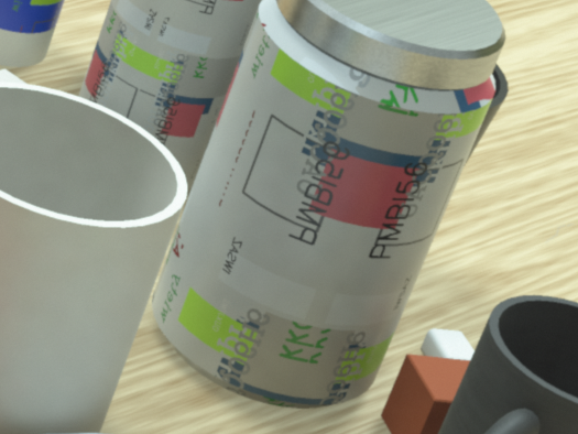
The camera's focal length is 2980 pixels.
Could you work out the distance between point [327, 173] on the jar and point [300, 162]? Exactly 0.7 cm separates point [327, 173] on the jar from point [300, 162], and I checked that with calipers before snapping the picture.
0.7 cm.

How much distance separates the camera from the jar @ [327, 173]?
Approximately 69.9 cm.

